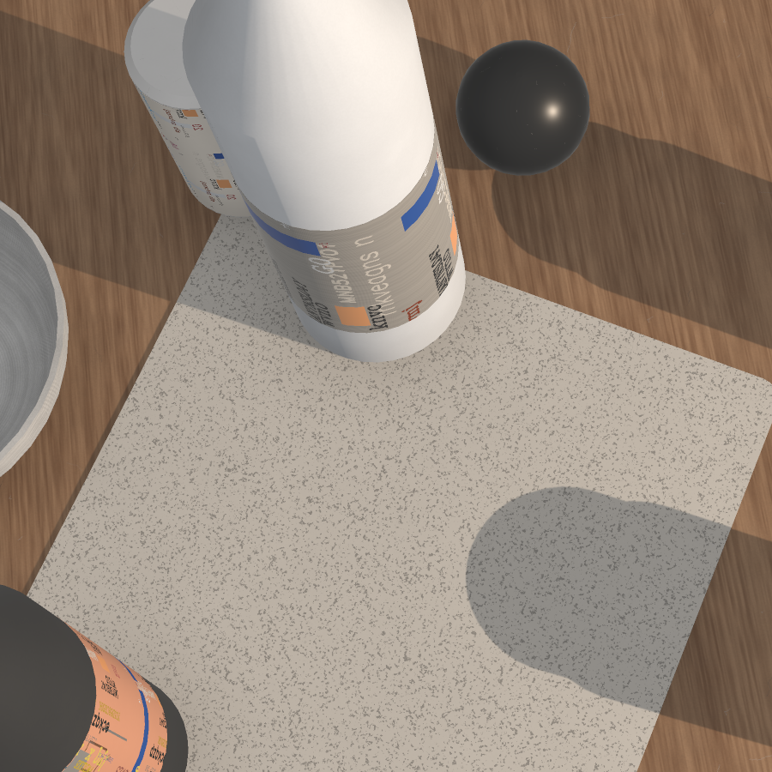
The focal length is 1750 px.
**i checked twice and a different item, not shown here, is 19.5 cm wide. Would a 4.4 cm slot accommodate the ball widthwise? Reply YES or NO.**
NO

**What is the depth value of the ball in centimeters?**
Depth: 83.9 cm.

